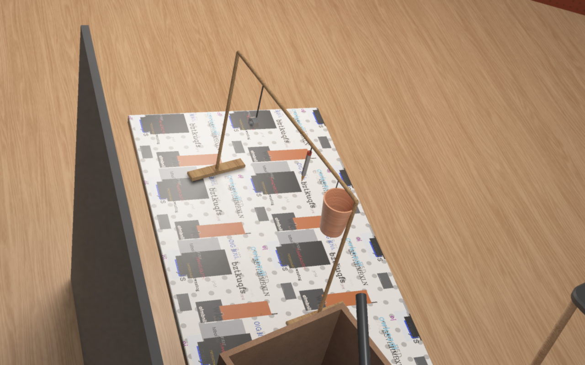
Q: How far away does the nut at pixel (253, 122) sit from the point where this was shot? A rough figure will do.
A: roughly 2.2 metres
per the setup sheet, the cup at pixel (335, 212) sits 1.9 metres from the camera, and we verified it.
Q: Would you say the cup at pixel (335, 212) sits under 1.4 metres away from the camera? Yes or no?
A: no
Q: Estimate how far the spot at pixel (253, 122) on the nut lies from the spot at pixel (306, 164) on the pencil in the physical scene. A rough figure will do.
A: roughly 0.2 metres
